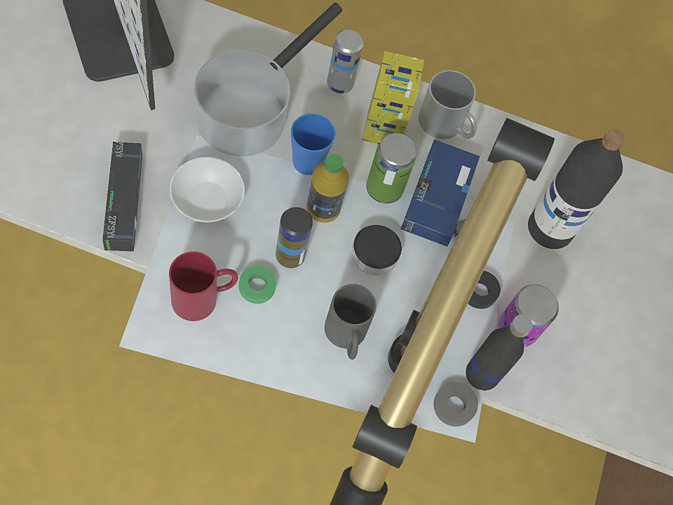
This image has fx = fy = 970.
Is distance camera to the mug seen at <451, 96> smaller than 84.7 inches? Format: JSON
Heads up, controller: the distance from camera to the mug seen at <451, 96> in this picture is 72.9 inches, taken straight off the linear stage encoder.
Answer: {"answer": true}
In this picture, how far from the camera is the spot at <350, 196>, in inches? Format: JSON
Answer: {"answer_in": 69.3}
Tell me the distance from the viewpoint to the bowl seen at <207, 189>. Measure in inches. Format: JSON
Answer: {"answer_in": 67.9}
